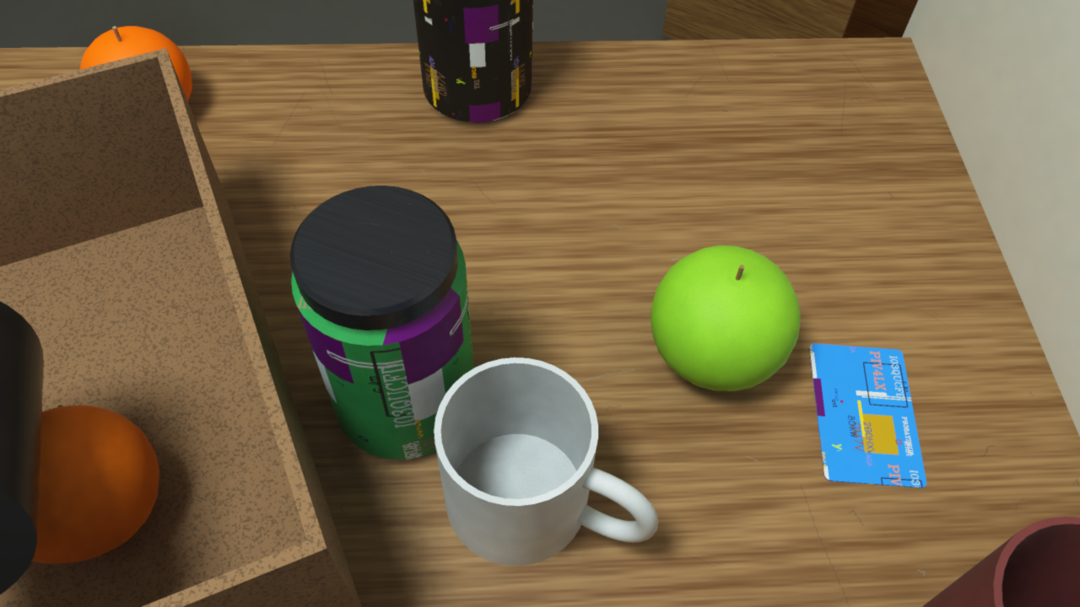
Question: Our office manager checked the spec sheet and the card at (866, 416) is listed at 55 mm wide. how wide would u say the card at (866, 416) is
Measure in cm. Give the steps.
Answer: True size = 5.5 cm (given)
No estimate is needed, so the answer is 5.5 cm.
